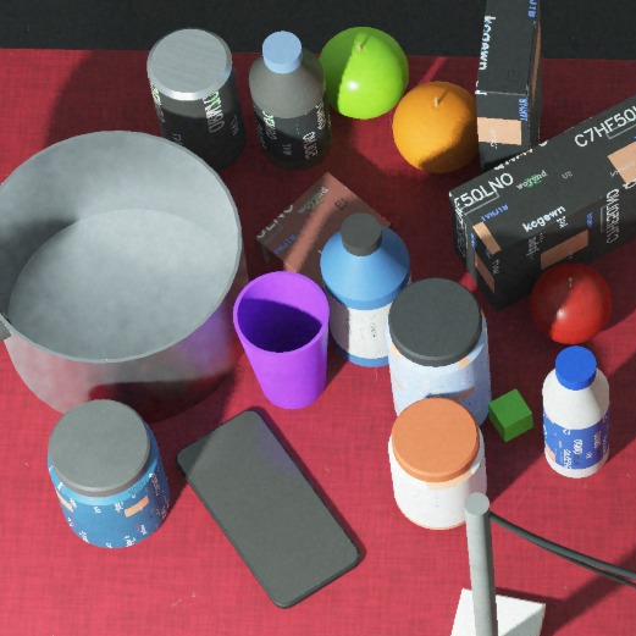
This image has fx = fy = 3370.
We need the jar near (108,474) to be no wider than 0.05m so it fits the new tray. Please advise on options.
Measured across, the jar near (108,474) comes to 0.08m.
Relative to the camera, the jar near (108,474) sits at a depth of 2.47m.
